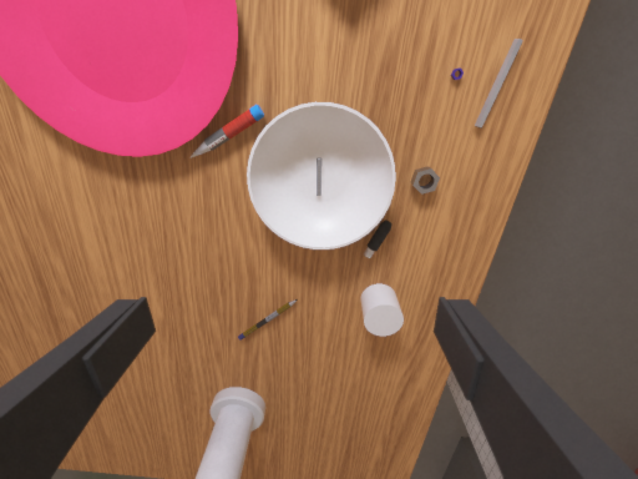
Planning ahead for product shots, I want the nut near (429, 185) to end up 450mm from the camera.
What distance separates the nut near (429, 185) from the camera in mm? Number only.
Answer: 342
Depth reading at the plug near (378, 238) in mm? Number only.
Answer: 363
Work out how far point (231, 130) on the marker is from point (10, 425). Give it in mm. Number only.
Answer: 307
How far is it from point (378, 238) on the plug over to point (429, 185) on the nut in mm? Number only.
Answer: 84
